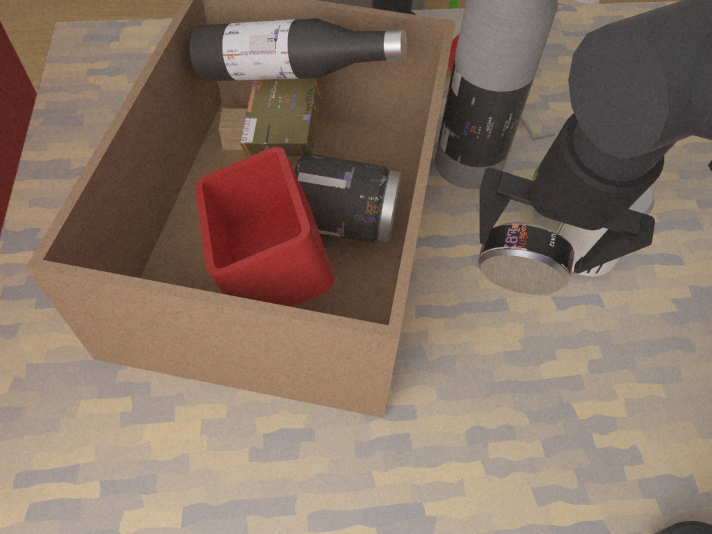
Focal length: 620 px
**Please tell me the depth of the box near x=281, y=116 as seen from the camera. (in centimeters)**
67.9 centimeters, roughly.

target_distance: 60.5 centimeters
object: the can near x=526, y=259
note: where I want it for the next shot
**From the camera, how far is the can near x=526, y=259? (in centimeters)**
Close to 55.1 centimeters.

